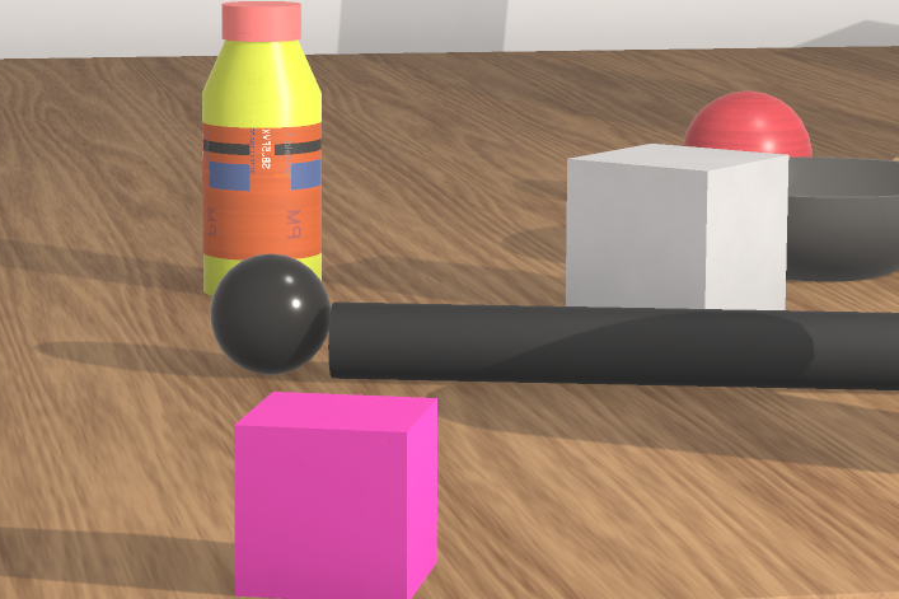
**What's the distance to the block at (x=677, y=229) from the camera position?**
44.8 inches

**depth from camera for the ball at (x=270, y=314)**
41 inches

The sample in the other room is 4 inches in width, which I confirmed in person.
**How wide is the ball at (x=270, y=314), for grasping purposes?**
1.5 inches

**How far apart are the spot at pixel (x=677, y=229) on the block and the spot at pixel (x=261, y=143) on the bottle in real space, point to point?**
6.5 inches

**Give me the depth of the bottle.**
47.2 inches

